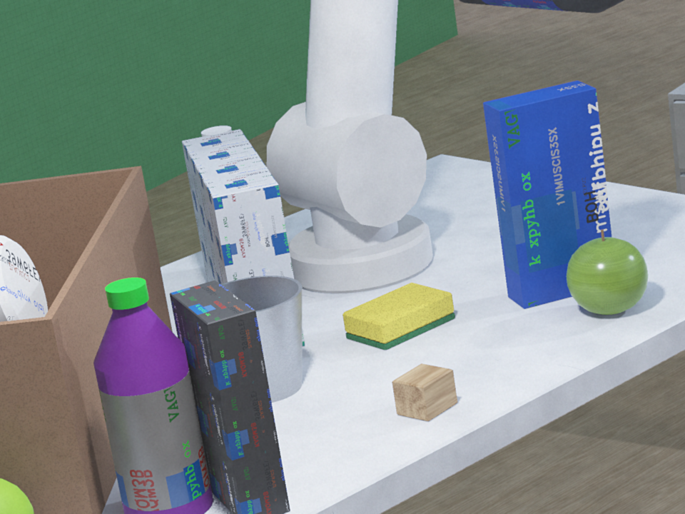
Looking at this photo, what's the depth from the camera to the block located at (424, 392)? 1.52 m
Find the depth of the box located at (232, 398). 1.37 m
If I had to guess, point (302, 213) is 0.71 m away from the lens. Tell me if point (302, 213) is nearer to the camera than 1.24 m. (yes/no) no
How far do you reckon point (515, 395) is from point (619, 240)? 0.2 m
